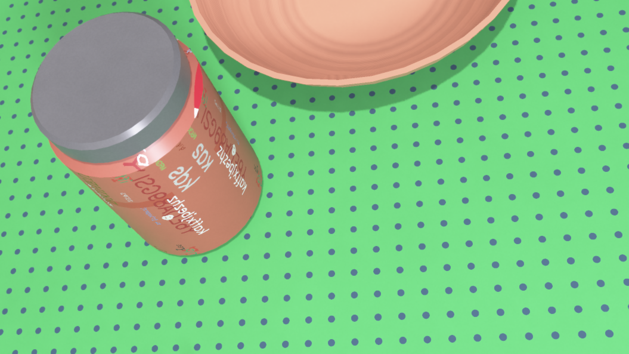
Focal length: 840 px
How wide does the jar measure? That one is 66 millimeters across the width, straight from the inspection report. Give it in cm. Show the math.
True size = 6.6 cm (your figure)
Answer: 6.6 cm
